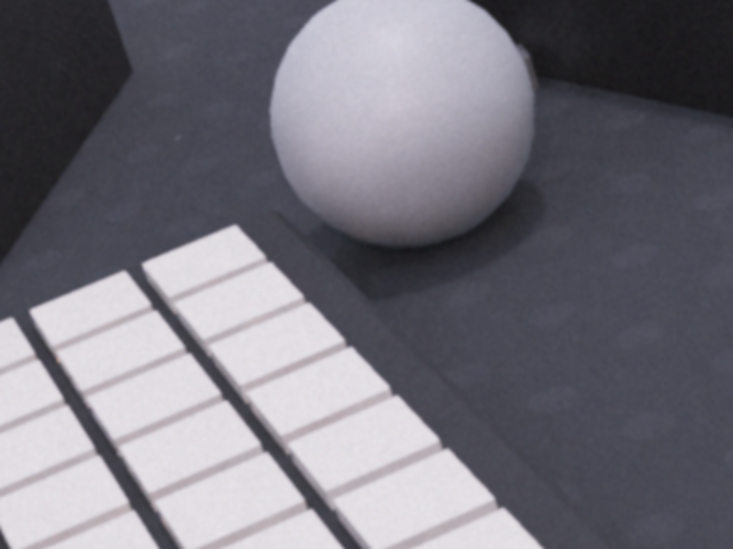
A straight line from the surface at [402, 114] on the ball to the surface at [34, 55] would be 12.2cm long.
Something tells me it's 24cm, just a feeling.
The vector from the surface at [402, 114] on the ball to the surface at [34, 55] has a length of 12.2cm.
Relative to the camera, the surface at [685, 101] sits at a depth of 45.5cm.
